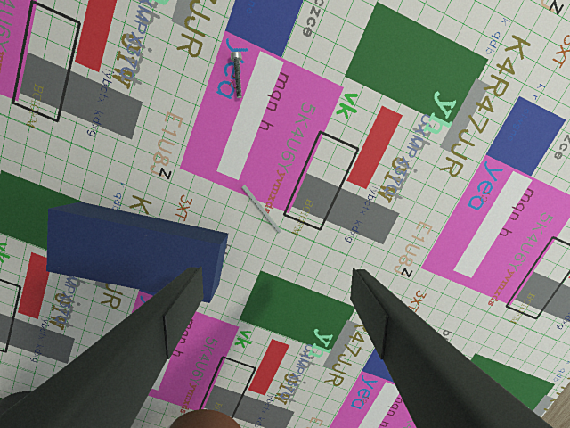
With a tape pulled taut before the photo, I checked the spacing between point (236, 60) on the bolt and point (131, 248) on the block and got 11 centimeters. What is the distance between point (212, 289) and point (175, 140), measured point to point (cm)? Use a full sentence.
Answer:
The segment joining point (212, 289) and point (175, 140) has a length of 8.4 centimeters.
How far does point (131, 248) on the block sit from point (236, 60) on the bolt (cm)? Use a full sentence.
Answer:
The 3D distance between point (236, 60) on the bolt and point (131, 248) on the block comes to 11 centimeters.
